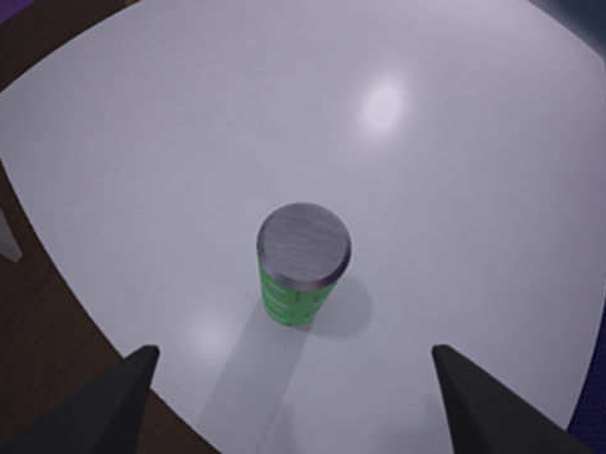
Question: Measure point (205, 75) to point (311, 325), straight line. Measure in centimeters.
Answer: about 36.3 cm

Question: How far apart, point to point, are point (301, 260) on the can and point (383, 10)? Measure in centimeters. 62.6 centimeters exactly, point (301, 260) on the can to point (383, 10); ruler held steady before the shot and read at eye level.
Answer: 62.6 cm

